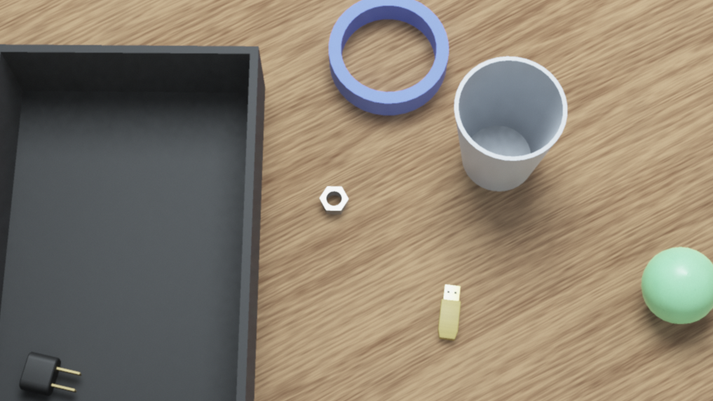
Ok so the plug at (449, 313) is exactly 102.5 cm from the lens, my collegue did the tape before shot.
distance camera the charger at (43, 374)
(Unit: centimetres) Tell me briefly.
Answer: Depth: 99.9 cm.
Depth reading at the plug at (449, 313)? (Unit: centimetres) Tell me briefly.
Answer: 102.5 cm from the camera.
